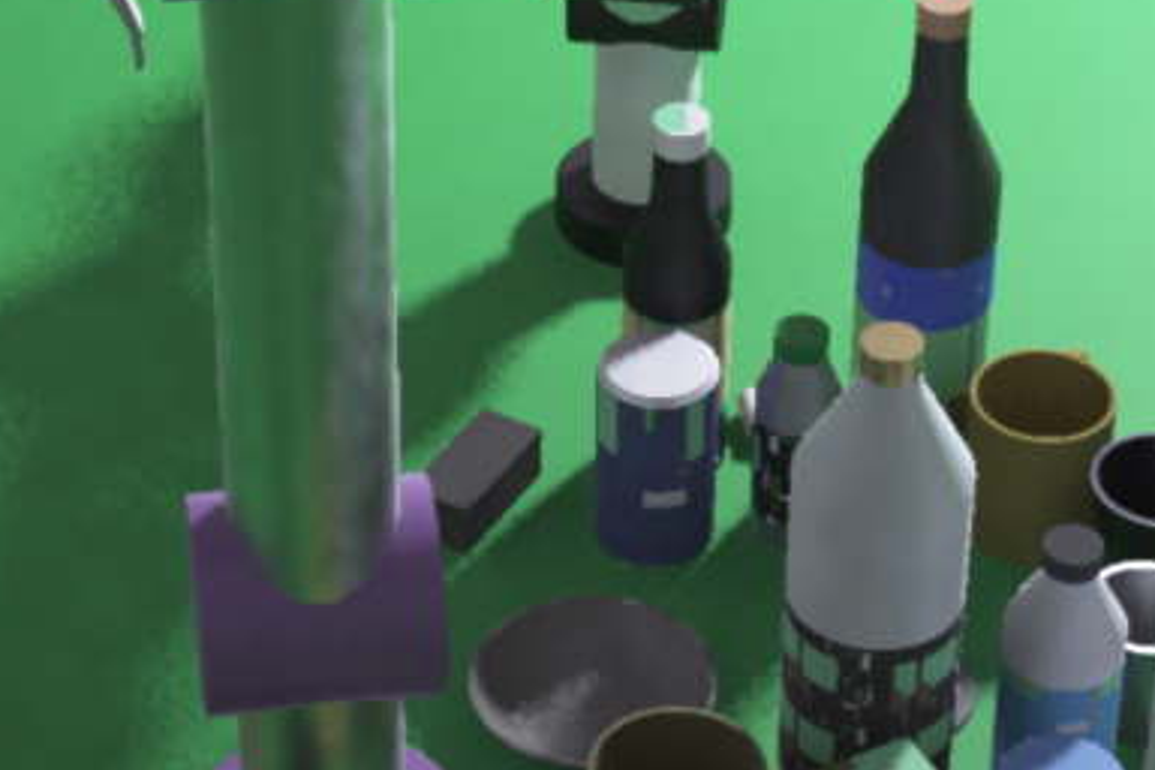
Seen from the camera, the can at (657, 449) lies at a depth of 234 cm.
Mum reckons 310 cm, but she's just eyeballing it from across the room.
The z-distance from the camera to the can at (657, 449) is 234 cm.
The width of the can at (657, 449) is 6 cm.
